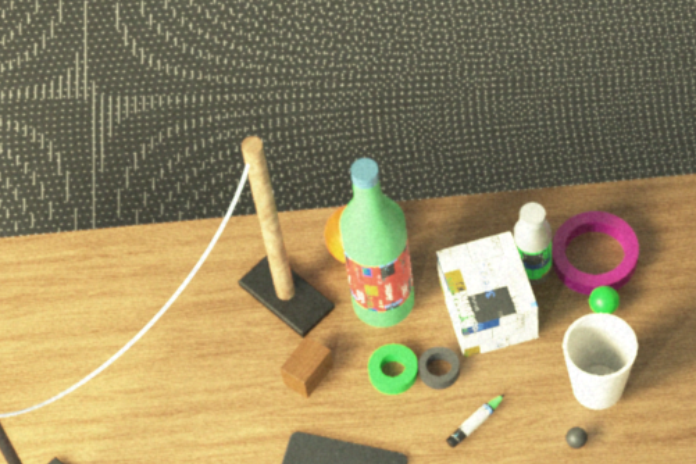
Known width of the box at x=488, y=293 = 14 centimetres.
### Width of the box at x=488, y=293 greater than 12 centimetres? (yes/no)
Yes

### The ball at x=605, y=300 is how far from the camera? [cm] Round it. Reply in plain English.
The distance between the lens and the ball at x=605, y=300 is 353 centimetres.

